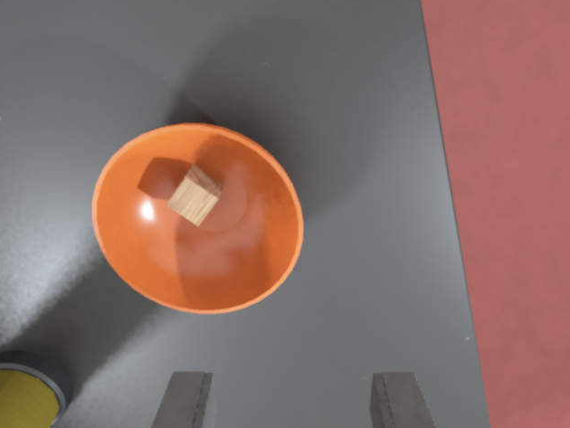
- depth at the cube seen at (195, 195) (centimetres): 32
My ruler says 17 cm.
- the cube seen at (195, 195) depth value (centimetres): 17
